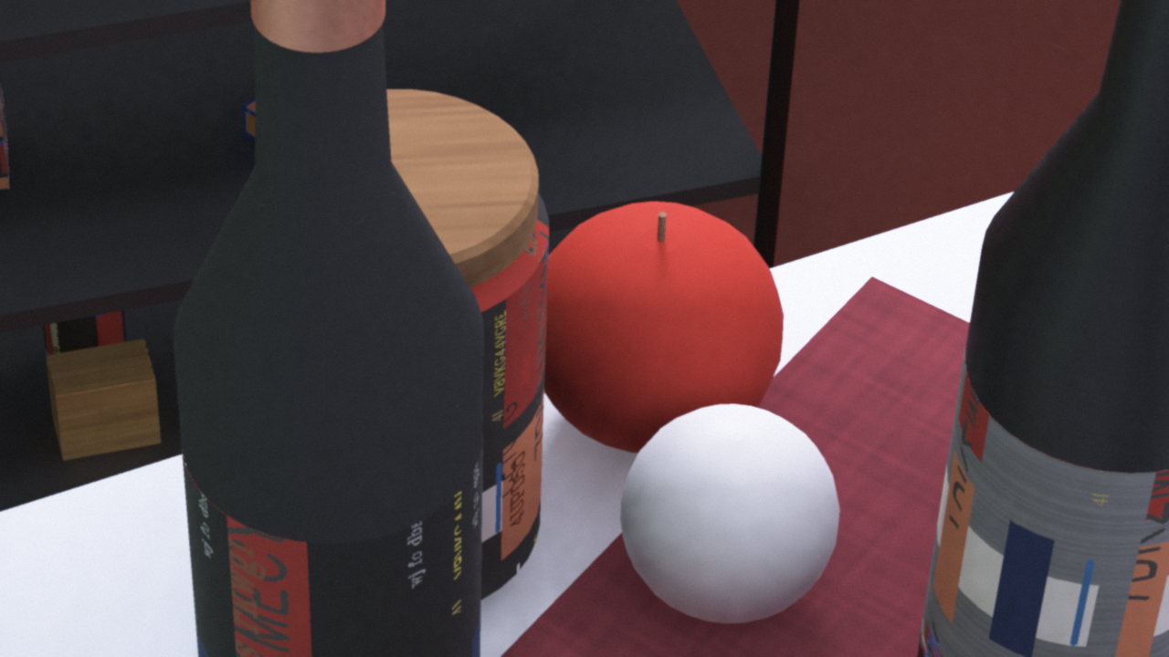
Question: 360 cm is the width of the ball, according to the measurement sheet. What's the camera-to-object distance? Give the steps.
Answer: 360 cm can't be right, so I'll go by the picture.
Real size ≈ 6.4 cm
Edge pixels: (632, 465), (826, 562)
Size in pixels = sqrt((826 - 632)^2 + (562 - 465)^2) = 217 px
Focal length ≈ 3140 px
Distance = focal length * real size / size in pixels = 3140 * 6.4 / 217 = 92.6 cm
